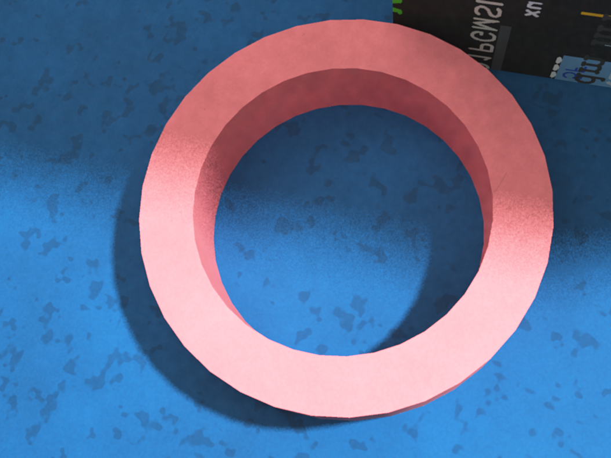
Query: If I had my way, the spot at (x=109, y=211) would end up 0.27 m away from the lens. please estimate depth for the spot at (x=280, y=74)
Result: 0.218 m.
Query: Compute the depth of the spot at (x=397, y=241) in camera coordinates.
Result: 0.227 m.
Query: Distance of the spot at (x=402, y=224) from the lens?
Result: 0.228 m.
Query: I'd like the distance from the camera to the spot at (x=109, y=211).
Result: 0.239 m.
